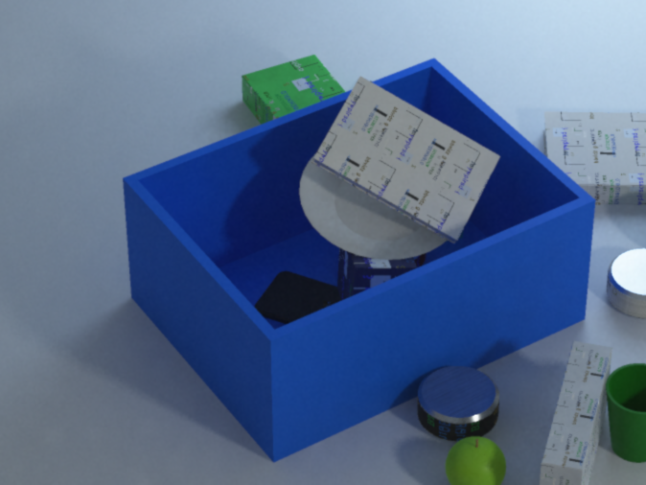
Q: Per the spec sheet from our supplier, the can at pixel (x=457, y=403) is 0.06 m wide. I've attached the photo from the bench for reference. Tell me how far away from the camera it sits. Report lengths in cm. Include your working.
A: Actual size = 6.0 cm (from the question)
Edges: (418, 404), (498, 404)
Size in the image = 498 - 418 = 80 px
Focal length ~ 2390 px
Distance from the camera = focal length * actual size / size in the image = 2390 * 6.0 / 80 = 179.2 cm
